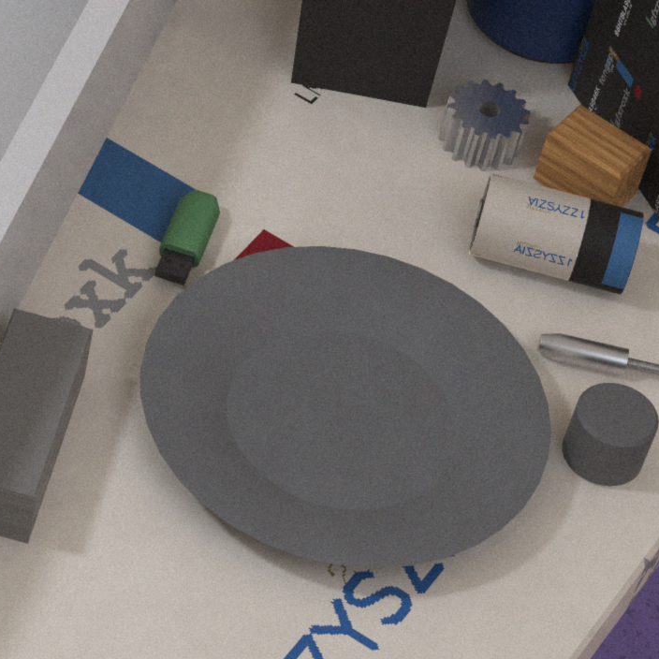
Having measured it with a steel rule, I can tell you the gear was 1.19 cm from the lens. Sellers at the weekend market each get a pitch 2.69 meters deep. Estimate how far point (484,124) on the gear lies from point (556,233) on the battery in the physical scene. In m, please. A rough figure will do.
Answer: Roughly 0.07 meters in a straight line.
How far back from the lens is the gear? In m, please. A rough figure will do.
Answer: It looks closer to 1.19 meters, so I'd double-check that 1.19 cm.
